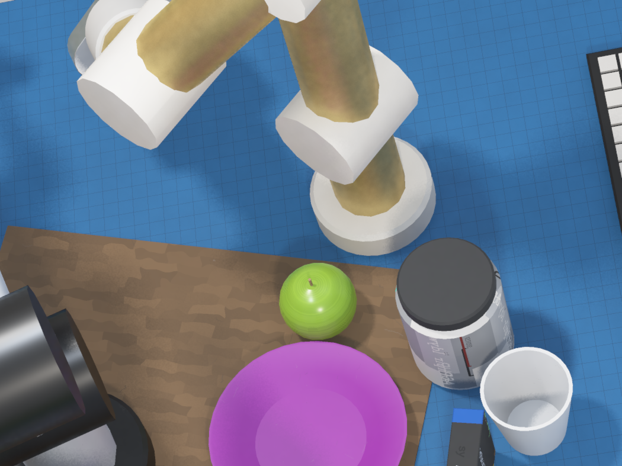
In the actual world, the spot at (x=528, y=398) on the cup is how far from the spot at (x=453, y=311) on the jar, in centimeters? 13 cm
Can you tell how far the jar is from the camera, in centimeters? 192 cm
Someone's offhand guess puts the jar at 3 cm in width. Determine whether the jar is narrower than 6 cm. no
